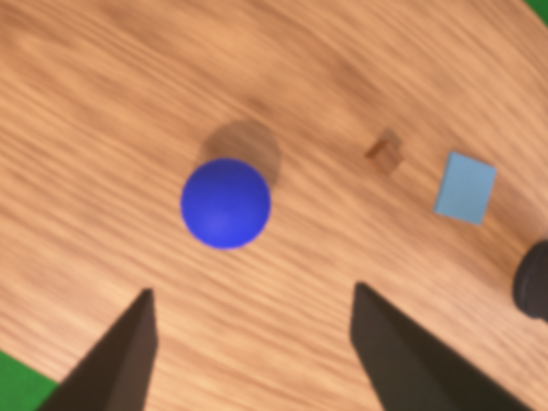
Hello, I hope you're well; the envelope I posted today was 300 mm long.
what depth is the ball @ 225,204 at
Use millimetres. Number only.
274
